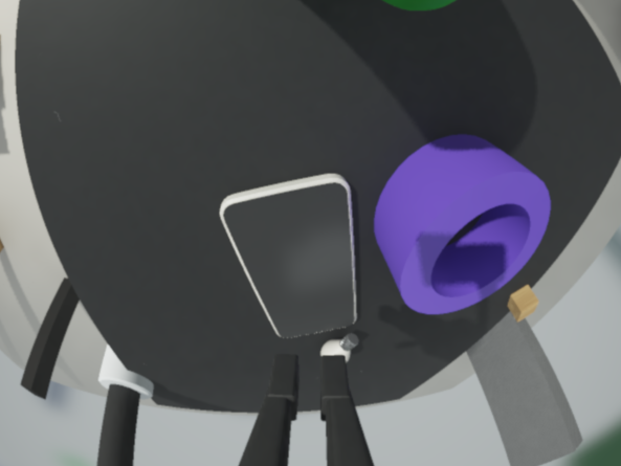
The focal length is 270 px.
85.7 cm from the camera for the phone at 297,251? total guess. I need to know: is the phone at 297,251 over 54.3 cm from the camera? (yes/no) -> no
